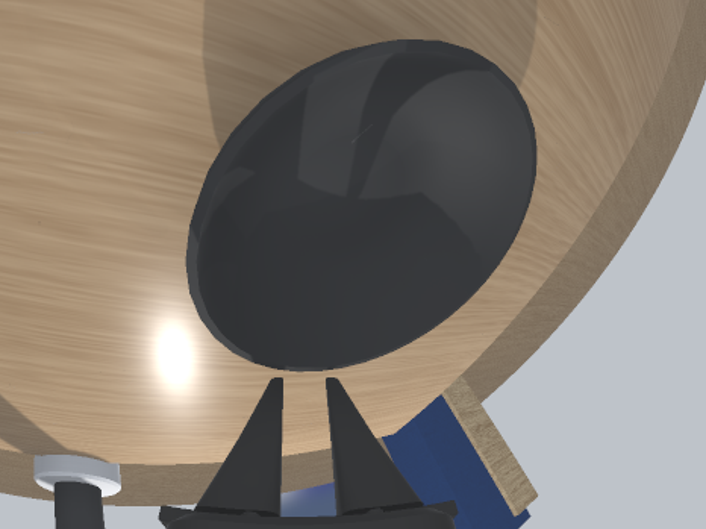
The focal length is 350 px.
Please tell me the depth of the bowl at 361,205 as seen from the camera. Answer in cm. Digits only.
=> 15.1
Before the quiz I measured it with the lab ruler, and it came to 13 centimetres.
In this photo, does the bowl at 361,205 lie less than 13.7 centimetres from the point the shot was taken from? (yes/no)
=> yes
